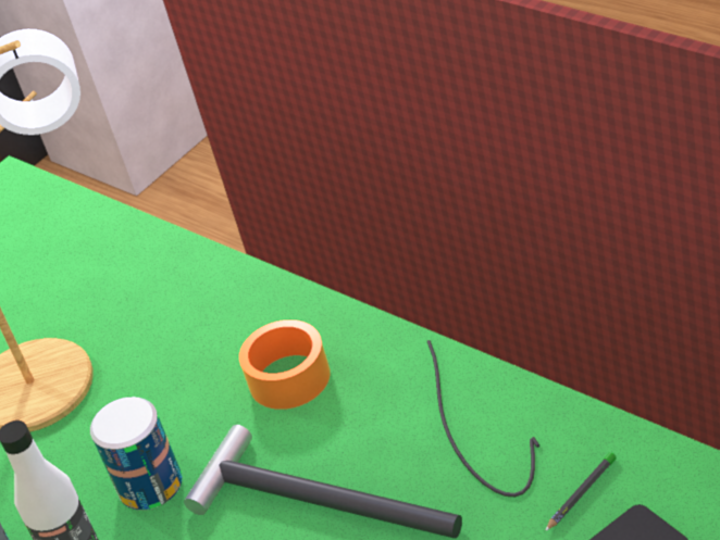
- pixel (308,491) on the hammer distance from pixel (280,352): 24 cm
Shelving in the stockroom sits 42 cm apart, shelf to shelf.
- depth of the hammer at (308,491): 180 cm
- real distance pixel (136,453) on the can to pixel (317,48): 81 cm
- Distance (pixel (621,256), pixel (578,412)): 46 cm
